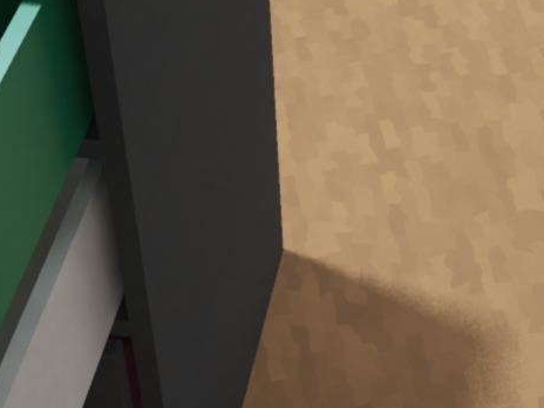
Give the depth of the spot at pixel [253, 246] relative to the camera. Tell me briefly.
Depth: 0.962m.
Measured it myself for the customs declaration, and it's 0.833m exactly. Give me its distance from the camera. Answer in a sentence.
I'll go with the given 0.833m.
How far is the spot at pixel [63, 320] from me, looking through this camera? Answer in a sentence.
The camera is 0.547m from the spot at pixel [63, 320].
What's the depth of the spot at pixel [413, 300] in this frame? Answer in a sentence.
That's 0.903m.
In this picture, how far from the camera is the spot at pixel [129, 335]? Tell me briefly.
0.621m from the camera.
